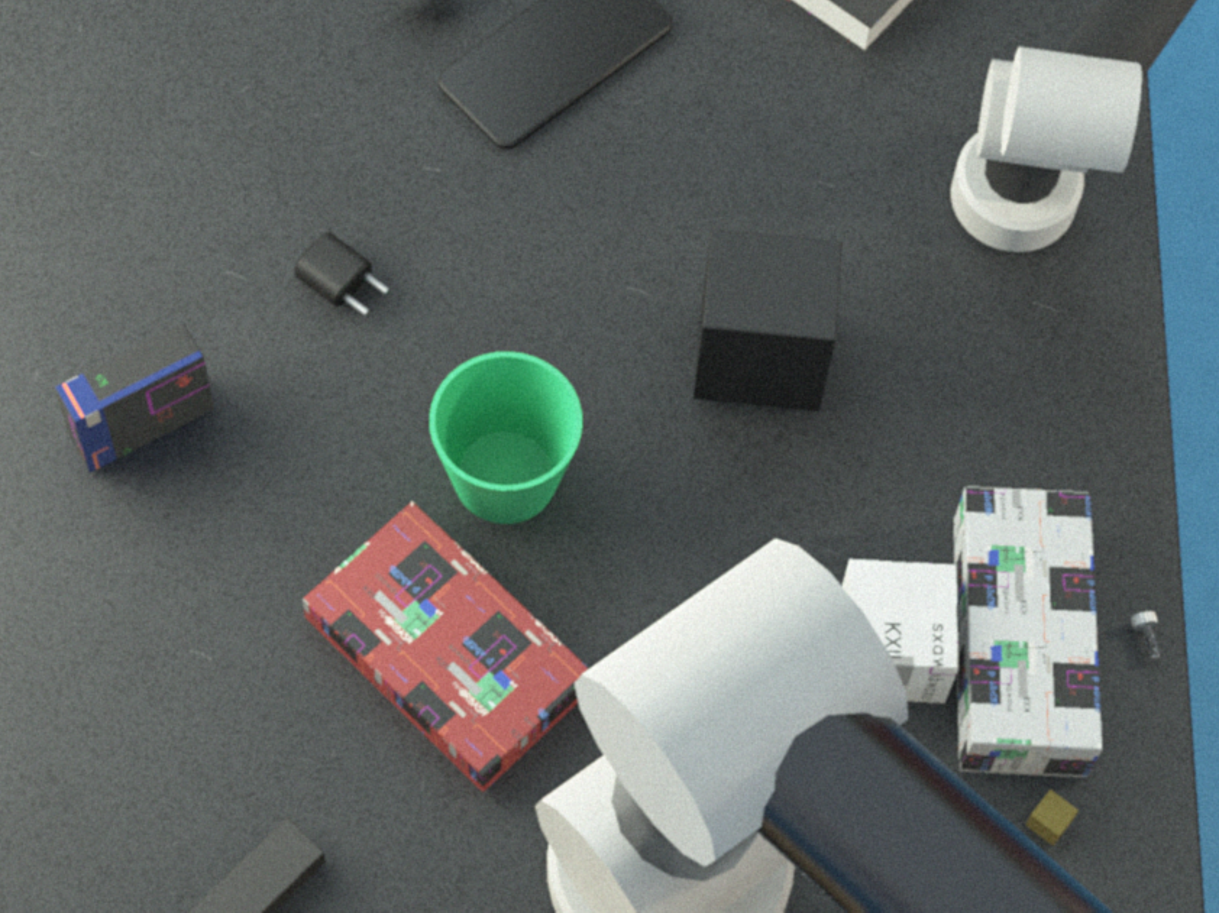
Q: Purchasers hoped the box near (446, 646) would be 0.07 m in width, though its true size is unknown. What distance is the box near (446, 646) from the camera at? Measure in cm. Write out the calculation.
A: True span: about 9.1 cm
Opposite edges: (391, 700), (502, 587)
Apparent span = sqrt((502 - 391)^2 + (700 - 587)^2) = 158 px
Focal length: about 2970 px
Depth = focal length * true span / apparent span = 2970 * 9.1 / 158 = 171.1 cm
